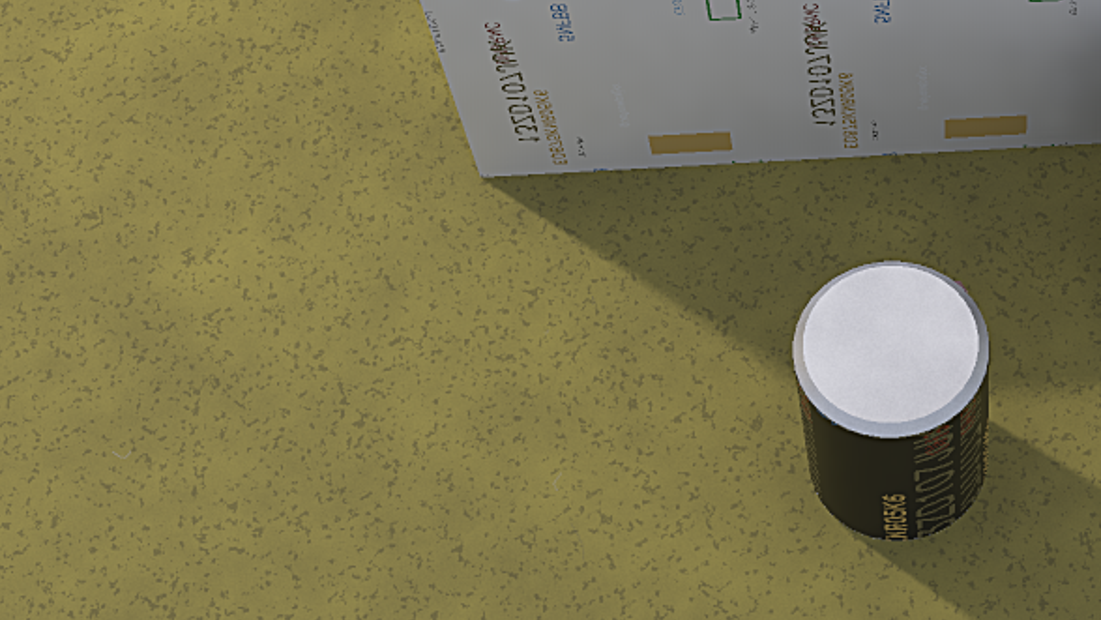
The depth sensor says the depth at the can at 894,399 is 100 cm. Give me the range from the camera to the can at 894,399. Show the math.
Distance from the camera = 100.0 cm (as stated)
There's nothing to calculate: the depth is 100.0 cm.
